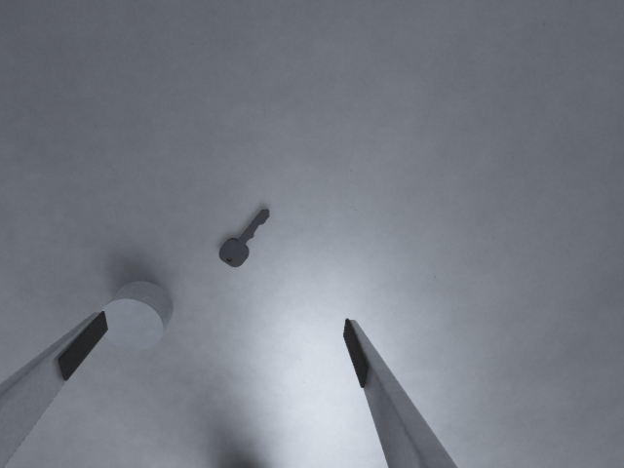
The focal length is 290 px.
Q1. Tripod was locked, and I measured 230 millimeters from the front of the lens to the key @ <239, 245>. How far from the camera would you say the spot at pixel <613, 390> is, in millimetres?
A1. 360 millimeters

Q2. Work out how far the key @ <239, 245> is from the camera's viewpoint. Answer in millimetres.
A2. 230 millimeters

